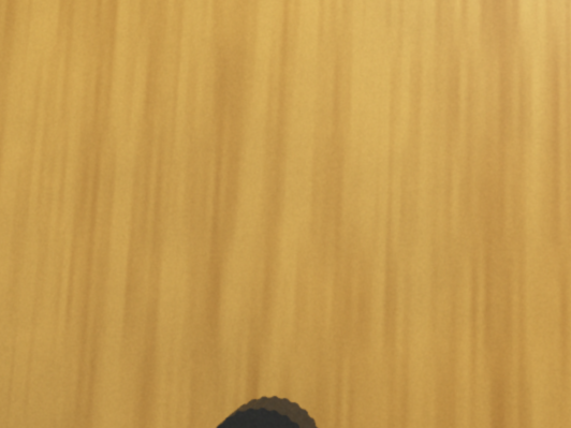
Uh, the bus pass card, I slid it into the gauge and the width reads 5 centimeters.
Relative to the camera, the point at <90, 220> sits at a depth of 19 centimeters.
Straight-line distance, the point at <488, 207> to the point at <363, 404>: 6 centimeters.
